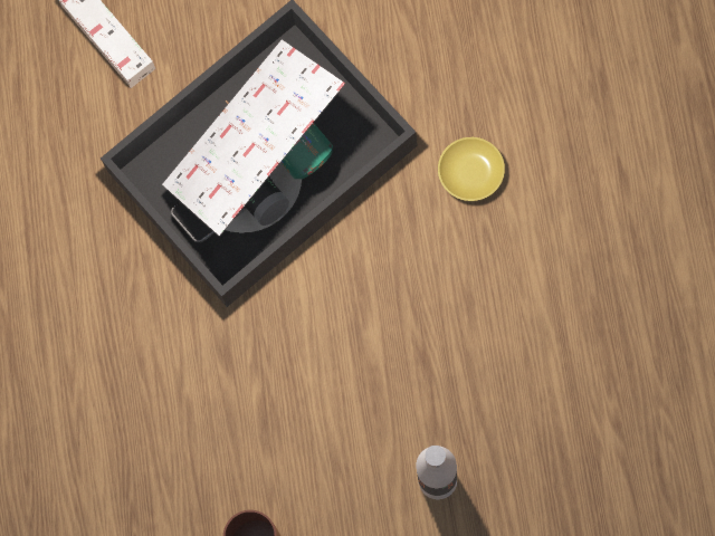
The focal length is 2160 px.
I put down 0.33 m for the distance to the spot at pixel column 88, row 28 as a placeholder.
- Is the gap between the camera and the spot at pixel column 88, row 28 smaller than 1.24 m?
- no
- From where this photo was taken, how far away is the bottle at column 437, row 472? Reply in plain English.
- The camera is 3.15 m from the bottle at column 437, row 472.
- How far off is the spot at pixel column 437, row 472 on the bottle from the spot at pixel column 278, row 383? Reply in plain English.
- 0.35 m
